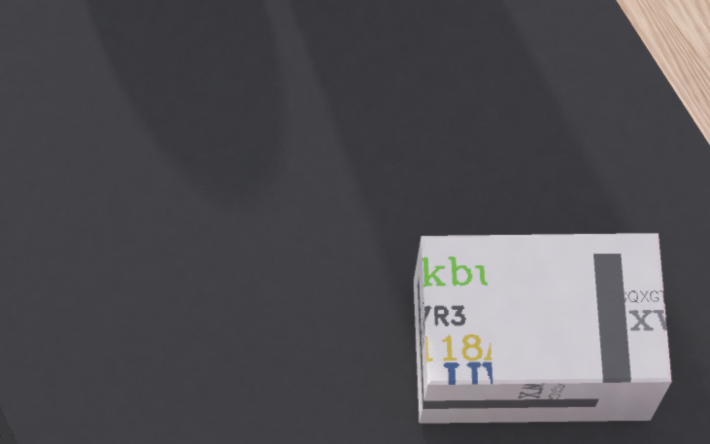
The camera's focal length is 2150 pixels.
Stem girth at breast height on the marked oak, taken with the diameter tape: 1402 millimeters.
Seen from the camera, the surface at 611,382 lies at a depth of 538 millimeters.
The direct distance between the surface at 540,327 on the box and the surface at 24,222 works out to 146 millimeters.
